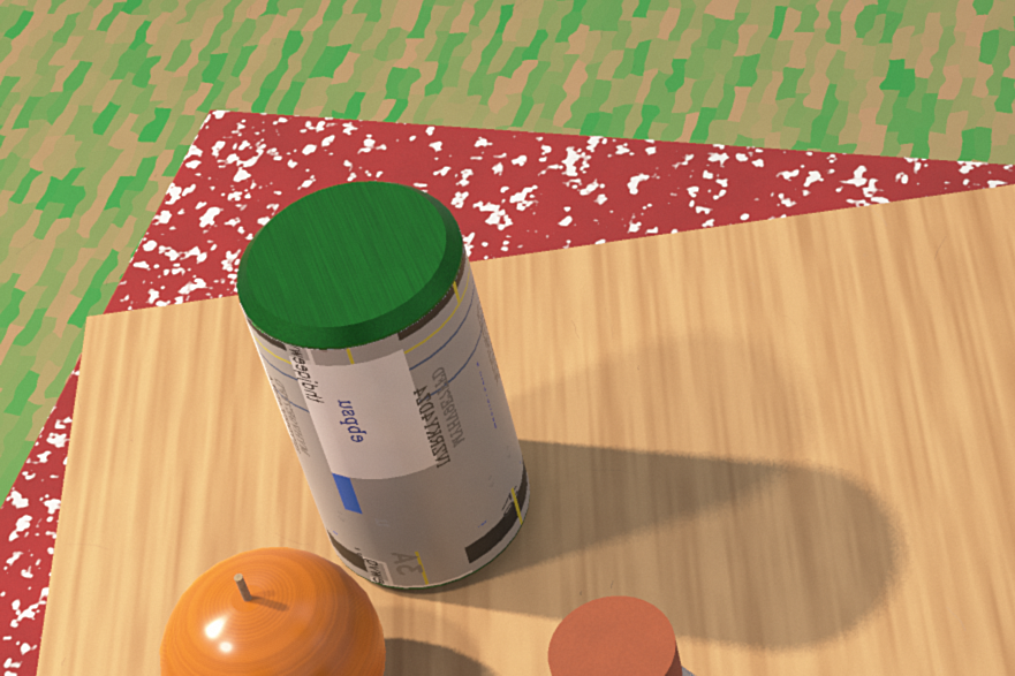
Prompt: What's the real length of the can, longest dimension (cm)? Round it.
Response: approx. 13 cm

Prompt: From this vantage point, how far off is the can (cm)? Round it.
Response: approx. 67 cm

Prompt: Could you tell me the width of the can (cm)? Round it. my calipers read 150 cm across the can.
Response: 150 cm can't be right. It looks like about 6 cm.

